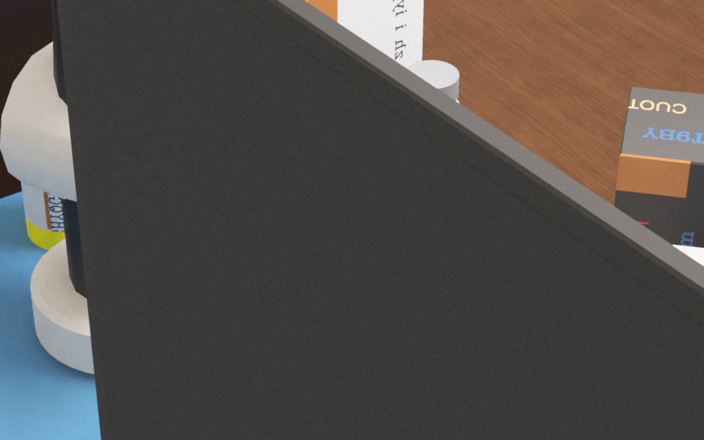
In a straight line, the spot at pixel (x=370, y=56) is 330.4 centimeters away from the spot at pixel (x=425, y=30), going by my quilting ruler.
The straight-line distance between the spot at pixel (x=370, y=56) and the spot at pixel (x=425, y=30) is 330.4 centimeters.
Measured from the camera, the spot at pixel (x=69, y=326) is 133.9 centimeters away.
